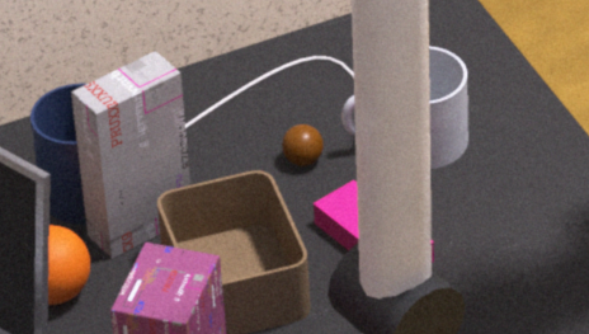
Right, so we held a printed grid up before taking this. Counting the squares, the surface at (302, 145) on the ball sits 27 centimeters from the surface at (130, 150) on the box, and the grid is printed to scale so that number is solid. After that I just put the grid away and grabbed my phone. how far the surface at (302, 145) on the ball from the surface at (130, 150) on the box It comes to 27 centimeters.
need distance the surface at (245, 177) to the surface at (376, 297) It comes to 42 centimeters.
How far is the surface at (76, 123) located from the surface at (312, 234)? I get 34 centimeters.
